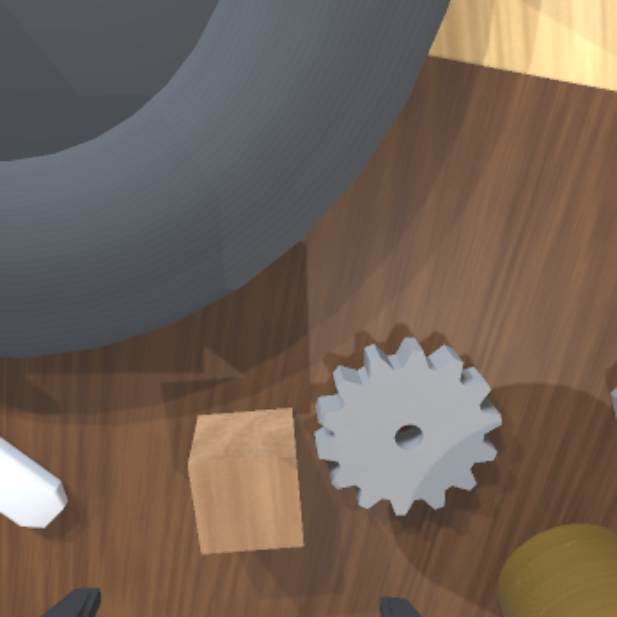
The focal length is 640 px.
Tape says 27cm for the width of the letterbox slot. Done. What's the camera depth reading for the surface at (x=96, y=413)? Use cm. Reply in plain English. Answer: I'd say 19.6 centimeters.
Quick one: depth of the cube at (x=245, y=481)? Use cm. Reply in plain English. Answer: The camera is 17.2 centimeters from the cube at (x=245, y=481).
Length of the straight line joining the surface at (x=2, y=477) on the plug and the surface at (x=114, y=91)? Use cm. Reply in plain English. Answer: Somewhere around 12 centimeters.
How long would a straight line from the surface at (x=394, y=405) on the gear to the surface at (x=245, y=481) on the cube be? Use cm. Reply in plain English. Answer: It comes to 4.9 centimeters.
